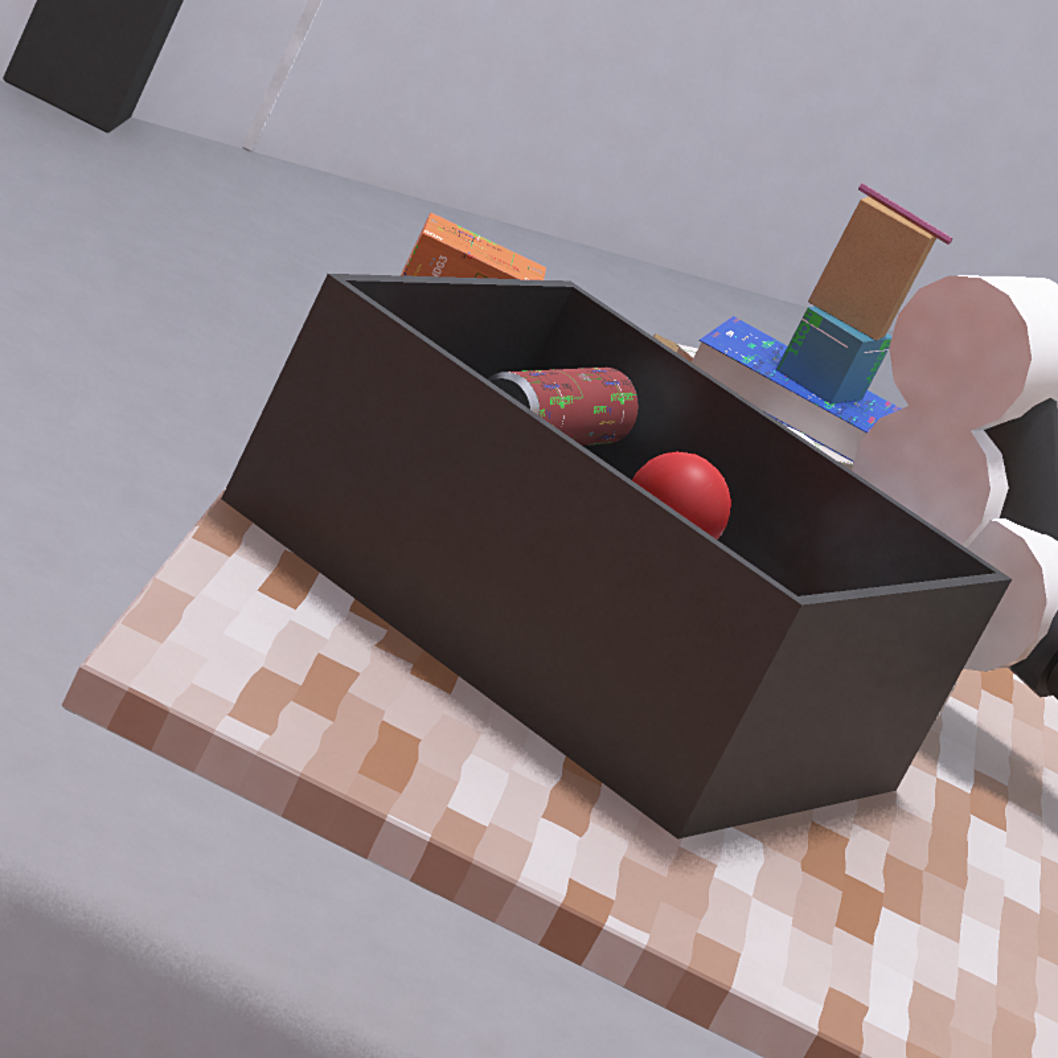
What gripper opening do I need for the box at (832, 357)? approximately 0.07 meters
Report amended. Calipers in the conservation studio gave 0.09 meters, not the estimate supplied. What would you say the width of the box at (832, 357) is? 0.09 meters
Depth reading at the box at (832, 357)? approximately 3.64 meters
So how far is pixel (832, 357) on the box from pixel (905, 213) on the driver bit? approximately 0.15 meters
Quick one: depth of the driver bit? approximately 3.64 meters
